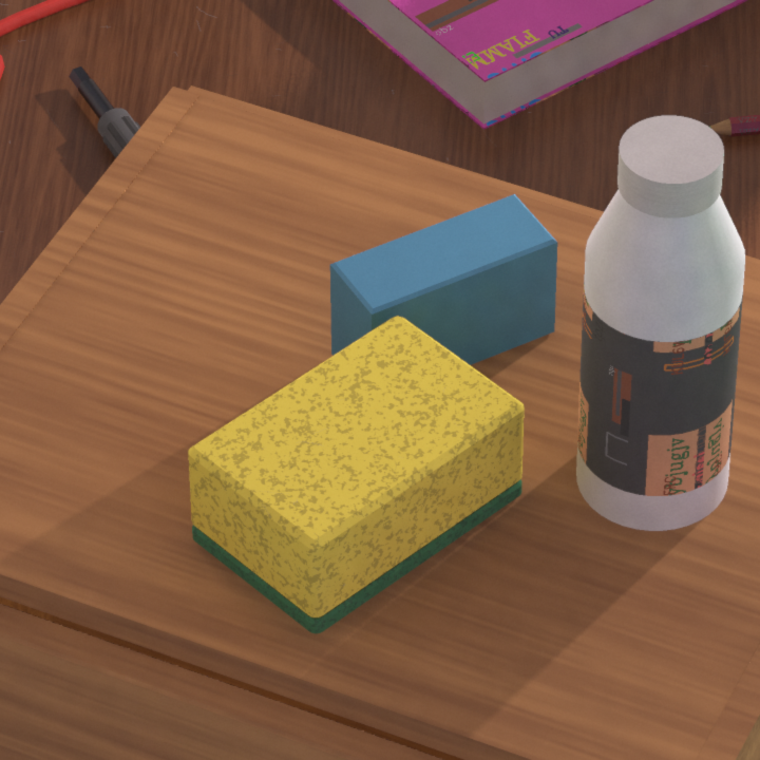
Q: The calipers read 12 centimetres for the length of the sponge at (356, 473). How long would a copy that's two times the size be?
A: 24 centimetres
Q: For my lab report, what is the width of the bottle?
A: 6 centimetres
